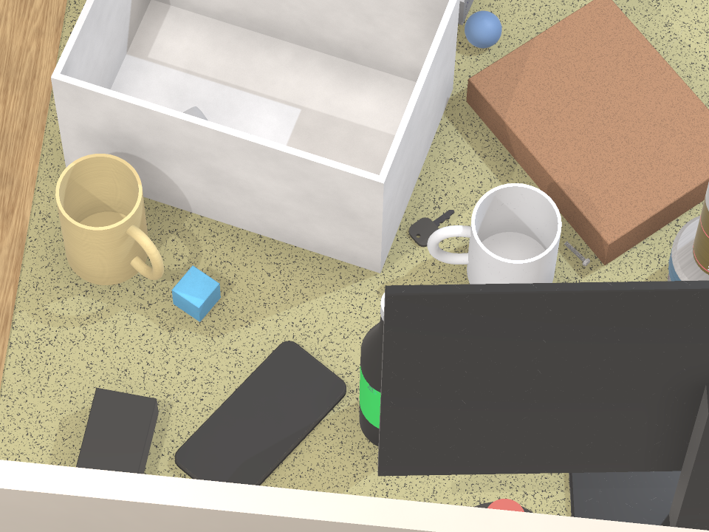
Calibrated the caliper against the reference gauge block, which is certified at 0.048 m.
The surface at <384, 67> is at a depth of 2.7 m.
